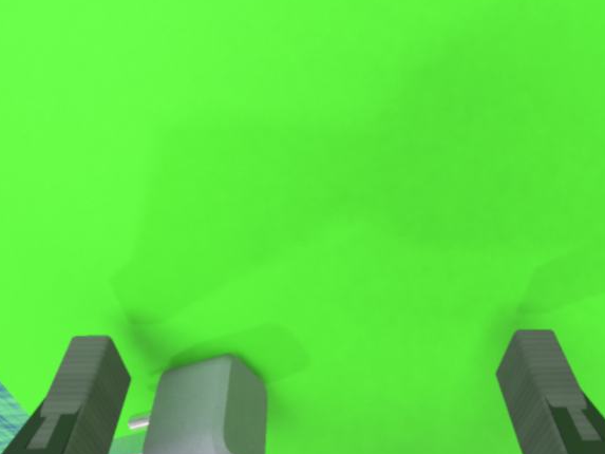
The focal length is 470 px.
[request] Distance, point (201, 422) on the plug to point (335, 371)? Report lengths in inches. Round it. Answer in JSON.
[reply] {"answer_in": 2}
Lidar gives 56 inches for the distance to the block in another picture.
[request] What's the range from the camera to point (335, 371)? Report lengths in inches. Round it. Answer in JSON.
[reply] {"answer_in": 6}
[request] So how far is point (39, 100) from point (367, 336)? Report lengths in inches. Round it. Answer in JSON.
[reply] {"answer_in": 4}
